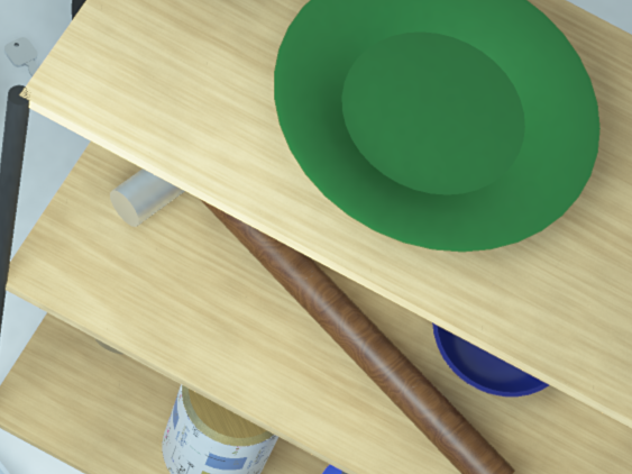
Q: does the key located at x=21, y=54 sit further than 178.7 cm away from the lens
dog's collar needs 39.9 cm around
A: No.
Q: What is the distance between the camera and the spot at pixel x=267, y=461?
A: 135.8 cm.
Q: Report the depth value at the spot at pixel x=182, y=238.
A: 118.3 cm.
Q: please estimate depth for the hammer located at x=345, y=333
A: 115.1 cm.
